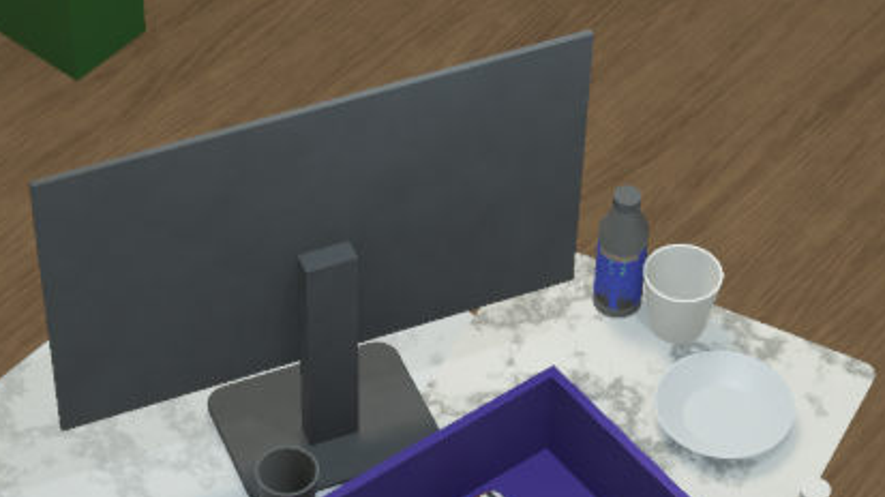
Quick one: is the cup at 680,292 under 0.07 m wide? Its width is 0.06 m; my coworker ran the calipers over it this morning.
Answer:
Yes
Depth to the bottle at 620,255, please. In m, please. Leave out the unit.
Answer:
2.38
